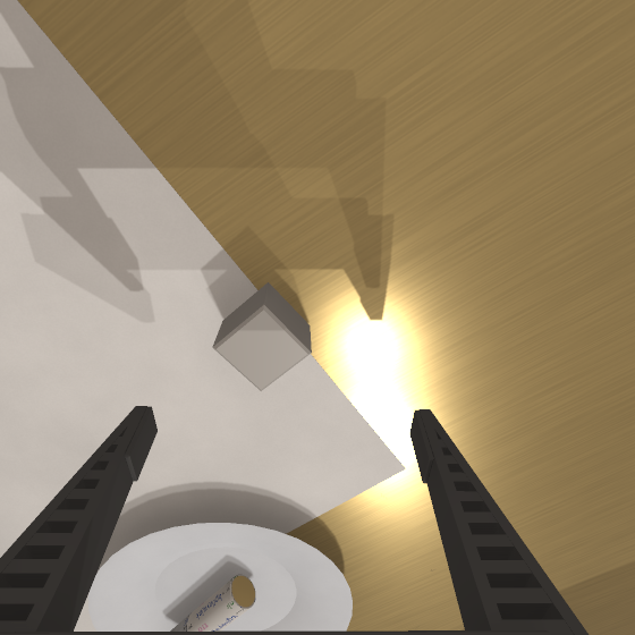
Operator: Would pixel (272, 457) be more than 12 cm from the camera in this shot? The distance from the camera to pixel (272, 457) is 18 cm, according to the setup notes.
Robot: yes
